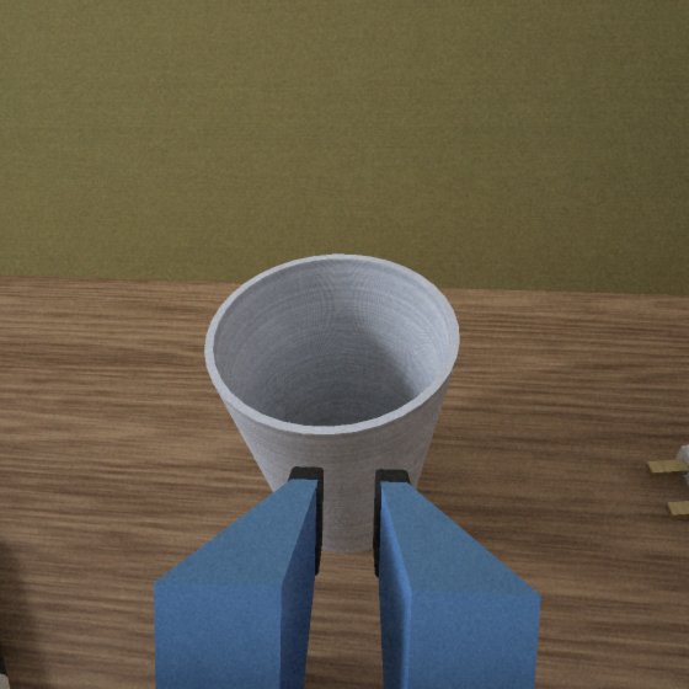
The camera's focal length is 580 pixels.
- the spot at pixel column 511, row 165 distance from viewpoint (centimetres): 59
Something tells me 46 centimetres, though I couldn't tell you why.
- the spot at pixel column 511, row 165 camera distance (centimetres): 59
